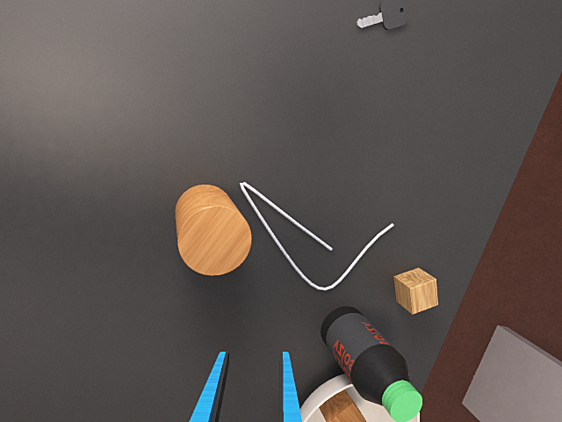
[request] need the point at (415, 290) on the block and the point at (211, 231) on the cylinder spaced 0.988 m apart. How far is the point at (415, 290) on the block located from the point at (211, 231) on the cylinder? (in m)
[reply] 0.24 m
